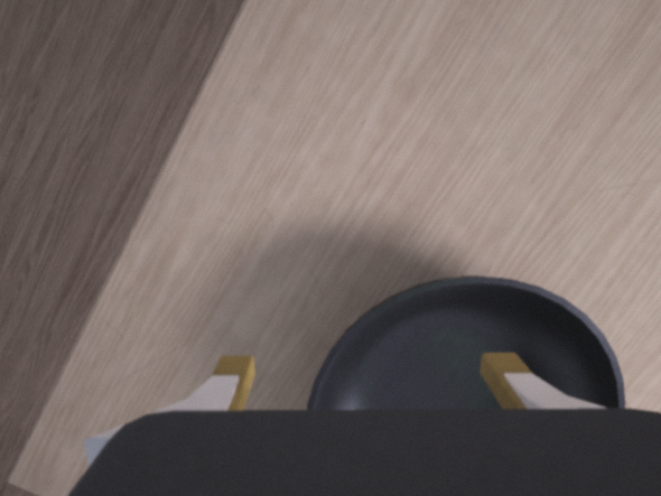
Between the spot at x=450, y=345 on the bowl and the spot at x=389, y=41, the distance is 0.155 metres.
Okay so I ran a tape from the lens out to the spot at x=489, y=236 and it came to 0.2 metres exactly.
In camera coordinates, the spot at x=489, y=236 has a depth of 0.2 metres.
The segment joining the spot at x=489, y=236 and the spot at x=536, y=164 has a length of 0.042 metres.
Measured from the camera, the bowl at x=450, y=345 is 0.21 metres away.
